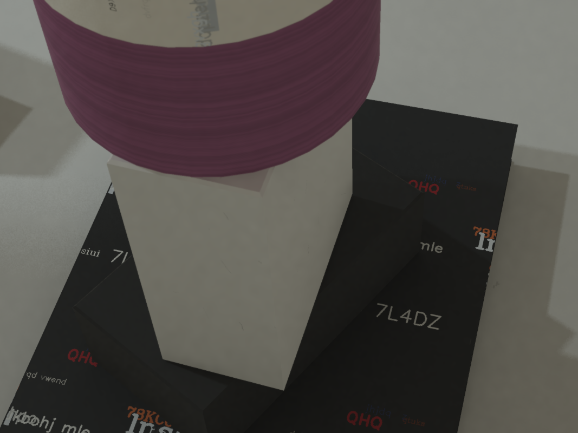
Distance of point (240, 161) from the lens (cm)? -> 24.1
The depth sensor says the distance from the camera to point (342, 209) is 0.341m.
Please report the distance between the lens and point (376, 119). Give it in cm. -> 41.5
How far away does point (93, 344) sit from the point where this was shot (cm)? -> 34.7
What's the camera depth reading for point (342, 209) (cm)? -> 34.1
